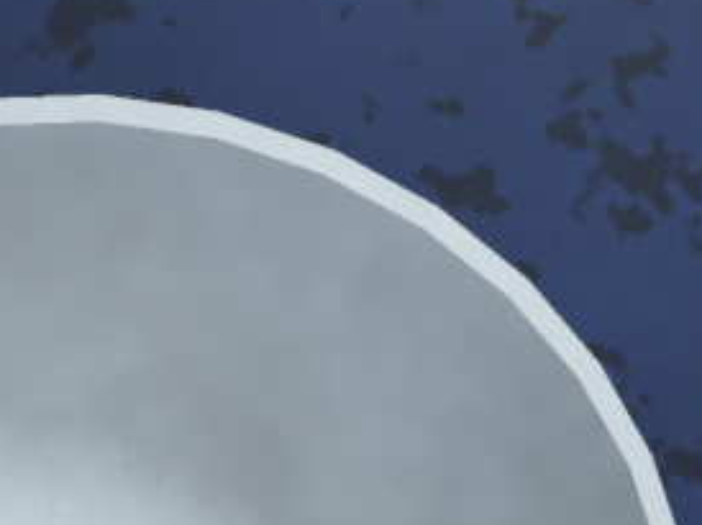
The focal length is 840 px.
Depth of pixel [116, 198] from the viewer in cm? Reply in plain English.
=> The distance from the camera to pixel [116, 198] is 12.5 centimeters.
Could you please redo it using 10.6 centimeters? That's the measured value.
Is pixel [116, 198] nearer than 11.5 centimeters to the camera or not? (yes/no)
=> Yes.
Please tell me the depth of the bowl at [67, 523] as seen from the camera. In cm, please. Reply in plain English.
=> The distance from the camera to the bowl at [67, 523] is 13.3 centimeters.
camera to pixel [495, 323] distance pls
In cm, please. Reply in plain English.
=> The distance between the lens and pixel [495, 323] is 9.8 centimeters.
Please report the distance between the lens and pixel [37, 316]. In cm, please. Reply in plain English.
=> The range from the camera to pixel [37, 316] is 12.3 centimeters.
